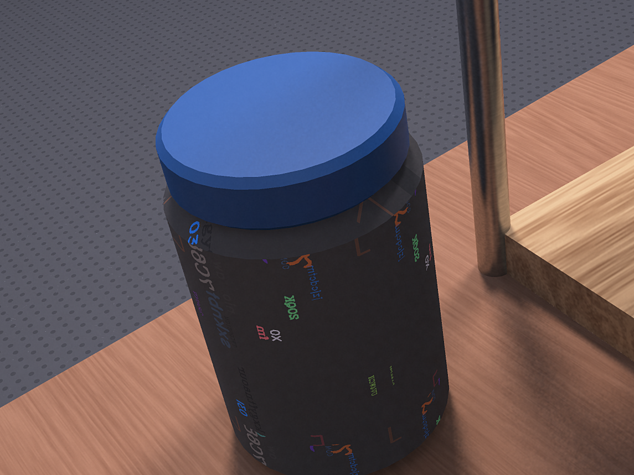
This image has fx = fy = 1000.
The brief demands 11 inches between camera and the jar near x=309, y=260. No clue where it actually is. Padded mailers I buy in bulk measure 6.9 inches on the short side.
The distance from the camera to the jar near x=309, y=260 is 9.1 inches.
